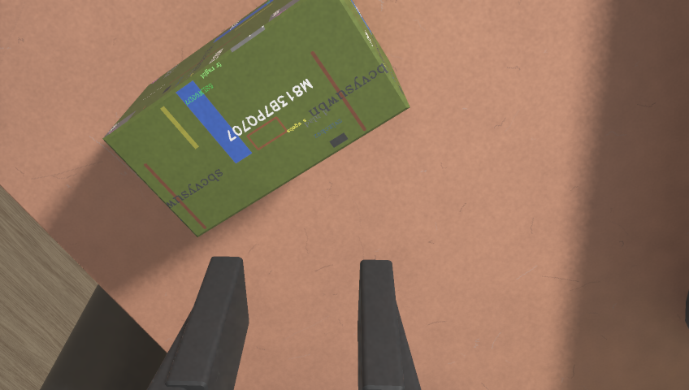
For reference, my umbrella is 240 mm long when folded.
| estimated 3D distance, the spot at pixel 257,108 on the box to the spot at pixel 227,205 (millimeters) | 29 |
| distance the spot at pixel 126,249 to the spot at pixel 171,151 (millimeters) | 83 |
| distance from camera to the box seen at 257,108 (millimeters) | 132 |
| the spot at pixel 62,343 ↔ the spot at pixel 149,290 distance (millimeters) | 1043 |
